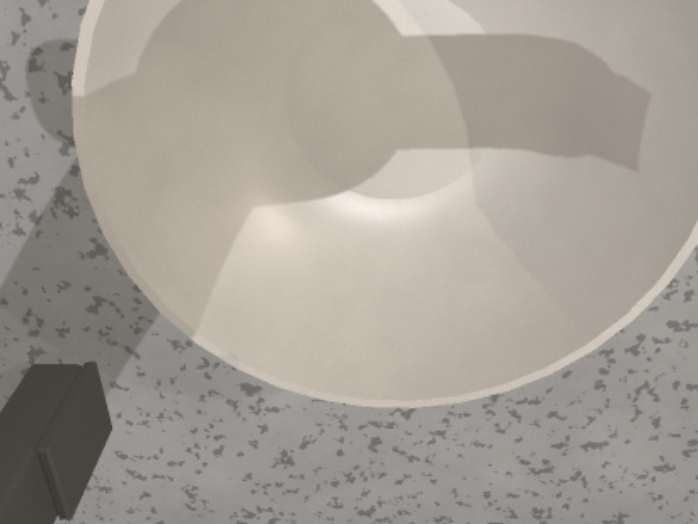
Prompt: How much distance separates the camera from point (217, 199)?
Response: 8.5in, roughly.

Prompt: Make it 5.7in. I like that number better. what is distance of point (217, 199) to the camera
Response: About 8.5in from the camera.

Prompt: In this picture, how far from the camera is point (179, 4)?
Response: Roughly 7in from the viewpoint.

